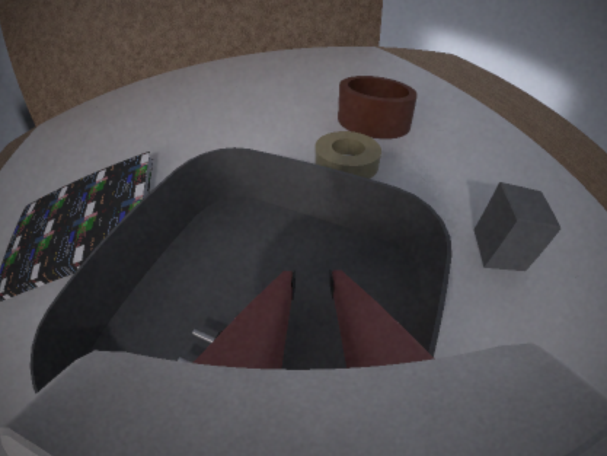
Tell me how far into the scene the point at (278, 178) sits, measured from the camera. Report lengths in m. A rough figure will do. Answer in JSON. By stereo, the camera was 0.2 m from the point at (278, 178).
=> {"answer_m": 0.2}
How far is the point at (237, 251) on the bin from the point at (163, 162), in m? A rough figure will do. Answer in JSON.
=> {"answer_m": 0.17}
